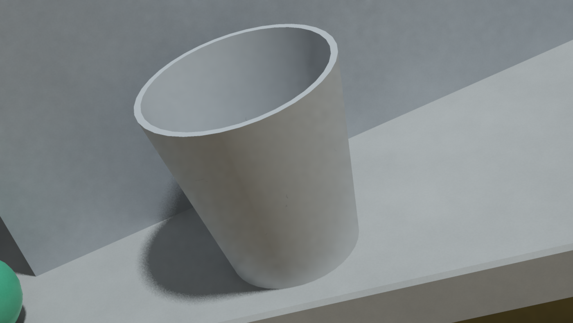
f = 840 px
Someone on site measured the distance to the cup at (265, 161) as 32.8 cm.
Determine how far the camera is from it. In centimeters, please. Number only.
32.8
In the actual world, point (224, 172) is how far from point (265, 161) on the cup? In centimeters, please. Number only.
1.7
